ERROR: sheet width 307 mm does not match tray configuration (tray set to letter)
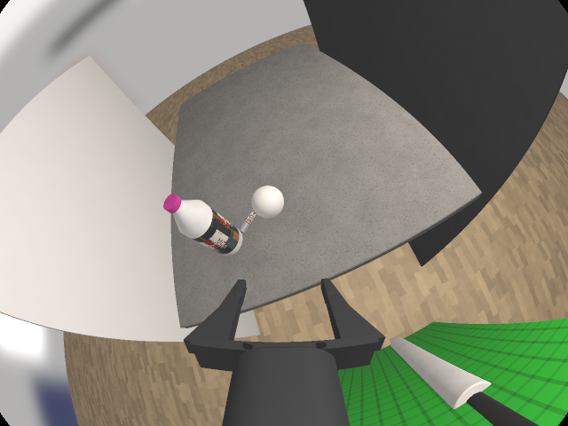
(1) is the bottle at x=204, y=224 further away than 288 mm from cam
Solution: Yes
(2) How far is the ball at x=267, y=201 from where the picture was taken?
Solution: Somewhere near 408 mm.
